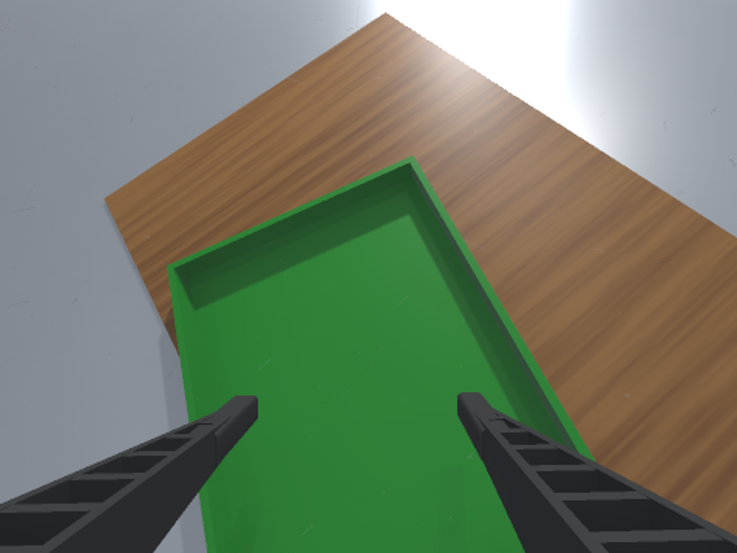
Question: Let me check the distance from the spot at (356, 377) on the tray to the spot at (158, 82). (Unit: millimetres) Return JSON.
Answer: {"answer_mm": 334}

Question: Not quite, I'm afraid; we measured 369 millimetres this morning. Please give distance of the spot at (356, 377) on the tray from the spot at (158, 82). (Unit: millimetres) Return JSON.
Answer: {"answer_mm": 369}

